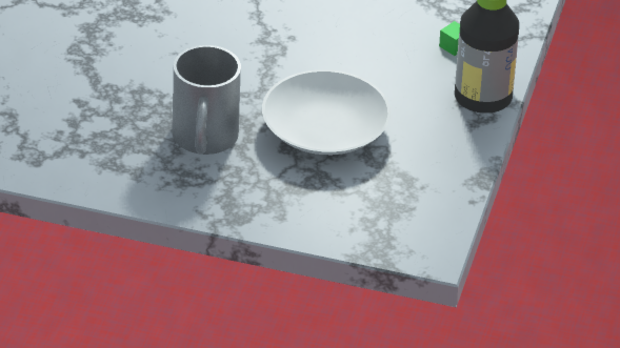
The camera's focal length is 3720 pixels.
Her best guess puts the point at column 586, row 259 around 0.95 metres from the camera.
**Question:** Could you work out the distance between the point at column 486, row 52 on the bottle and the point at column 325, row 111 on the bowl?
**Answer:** Roughly 0.18 metres.

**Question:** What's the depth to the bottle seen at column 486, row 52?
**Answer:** Roughly 3.73 metres.

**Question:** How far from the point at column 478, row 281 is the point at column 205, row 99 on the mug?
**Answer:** Roughly 1.29 metres.

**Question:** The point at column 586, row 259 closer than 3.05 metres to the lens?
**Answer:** No.

